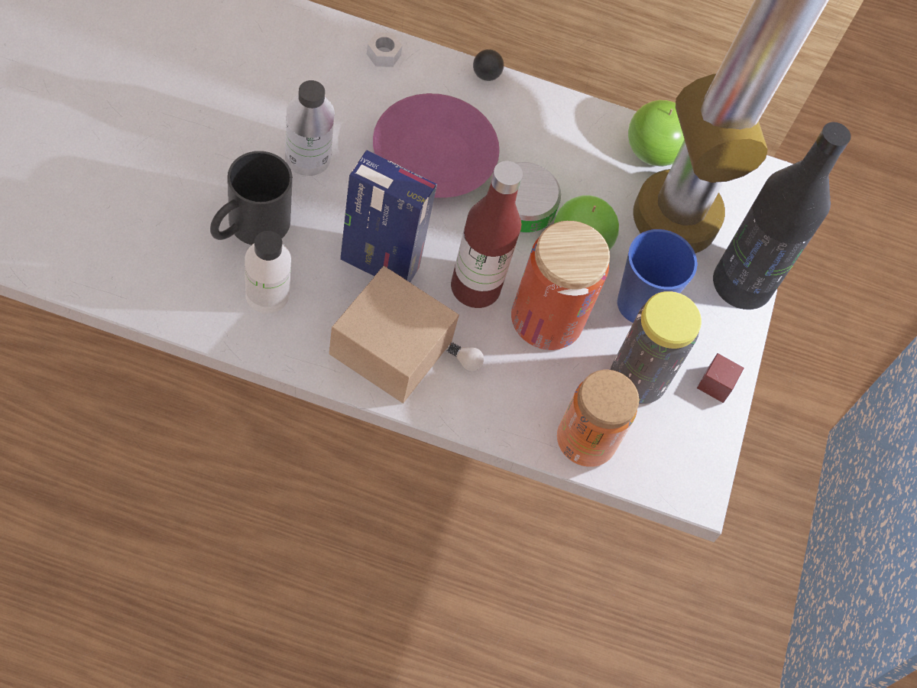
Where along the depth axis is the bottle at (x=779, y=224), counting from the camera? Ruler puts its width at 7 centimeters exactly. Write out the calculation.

Physical size ≈ 7.0 cm (as stated)
Endpoints: (757, 195), (814, 233)
Apparent size = sqrt((814 - 757)^2 + (233 - 195)^2) = 69 px
Focal length ≈ 1350 px
Depth = focal length * physical size / apparent size = 1350 * 7.0 / 69 = 137.0 cm
